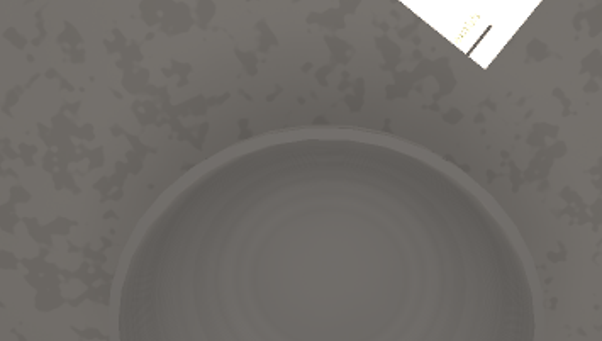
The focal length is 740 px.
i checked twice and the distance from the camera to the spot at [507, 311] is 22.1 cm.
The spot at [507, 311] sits 22.1 cm from the camera.
